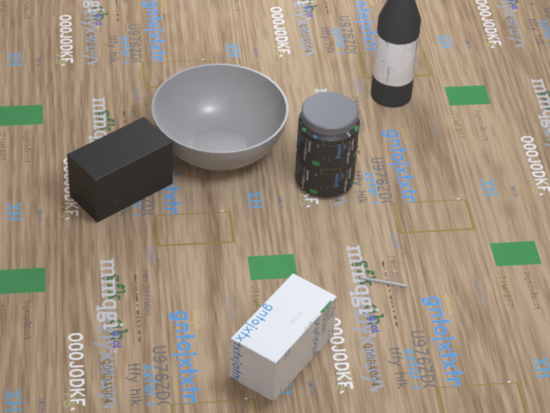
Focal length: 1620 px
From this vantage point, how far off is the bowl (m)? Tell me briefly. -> Seen from the camera, the bowl lies at a depth of 2.29 metres.
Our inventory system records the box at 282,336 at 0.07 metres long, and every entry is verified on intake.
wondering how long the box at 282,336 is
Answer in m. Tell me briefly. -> The span of the box at 282,336 along its longest direction is 0.07 metres.
